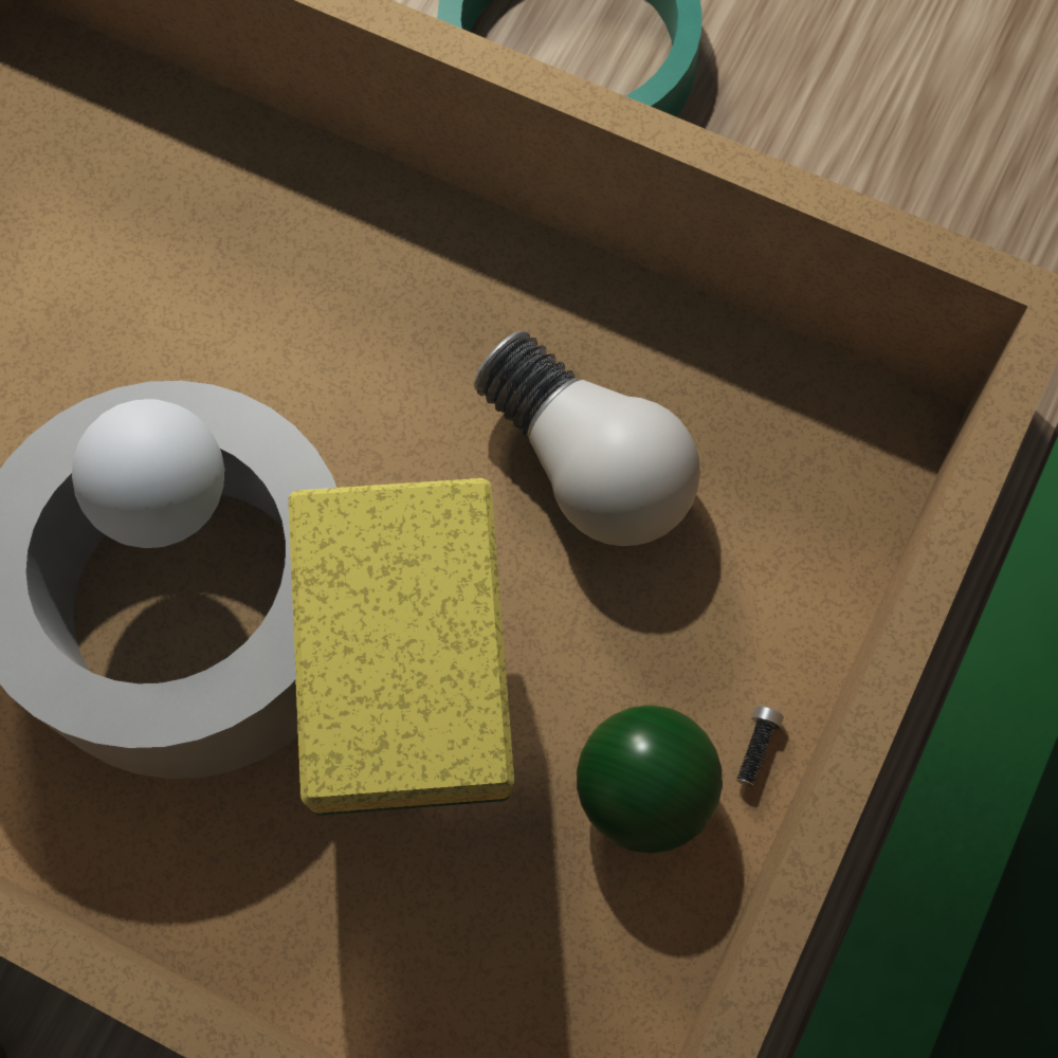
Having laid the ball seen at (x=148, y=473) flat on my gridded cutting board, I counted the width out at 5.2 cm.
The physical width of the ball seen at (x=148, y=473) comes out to 5.2 cm.
